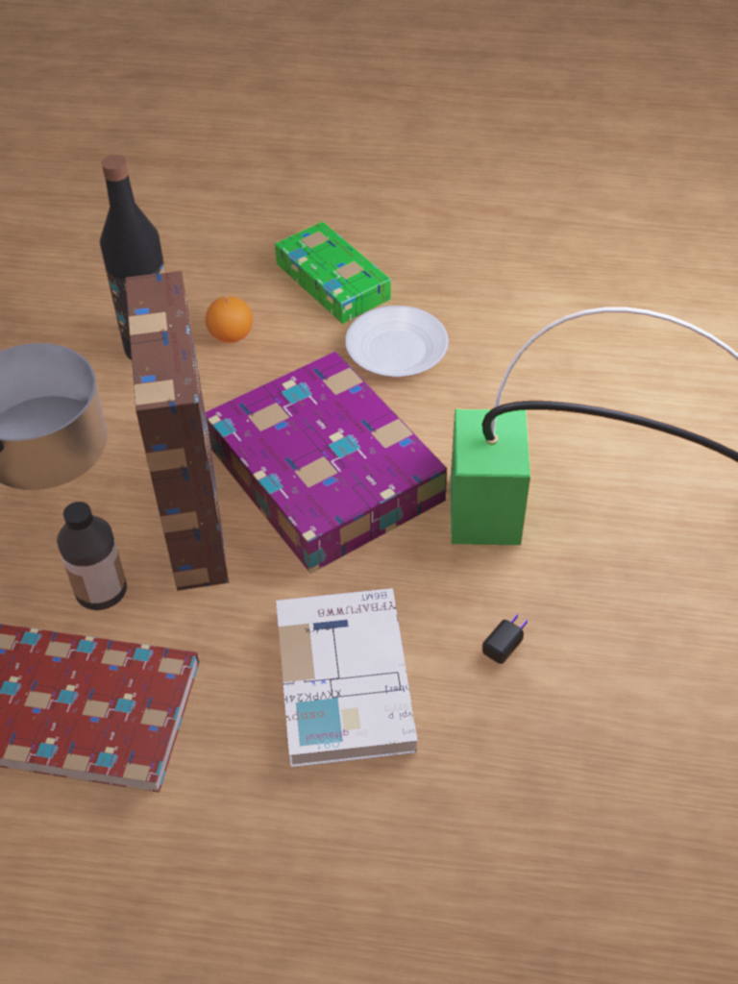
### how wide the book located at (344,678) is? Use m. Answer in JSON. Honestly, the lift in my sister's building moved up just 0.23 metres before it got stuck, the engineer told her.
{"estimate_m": 0.13}

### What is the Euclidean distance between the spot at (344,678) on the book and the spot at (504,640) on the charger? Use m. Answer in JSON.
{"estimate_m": 0.18}

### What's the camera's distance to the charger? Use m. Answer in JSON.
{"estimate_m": 1.33}

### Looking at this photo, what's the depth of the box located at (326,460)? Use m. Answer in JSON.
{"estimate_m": 1.46}

